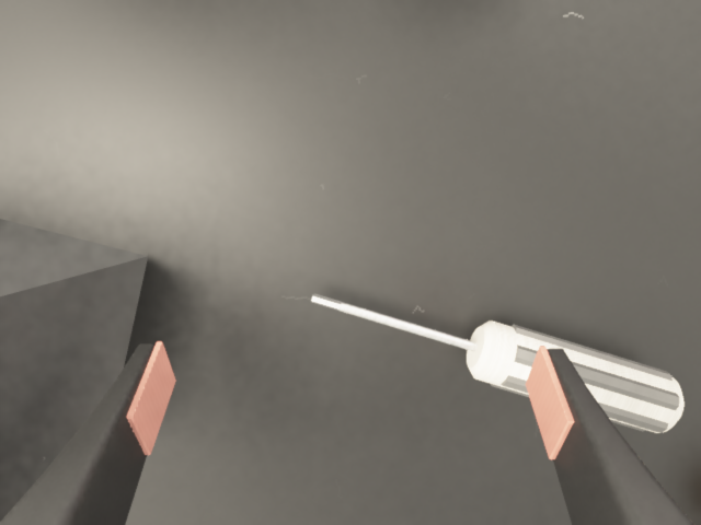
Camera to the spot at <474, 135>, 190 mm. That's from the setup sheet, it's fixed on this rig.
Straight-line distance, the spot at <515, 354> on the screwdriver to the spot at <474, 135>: 83 mm.
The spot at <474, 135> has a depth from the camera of 190 mm.
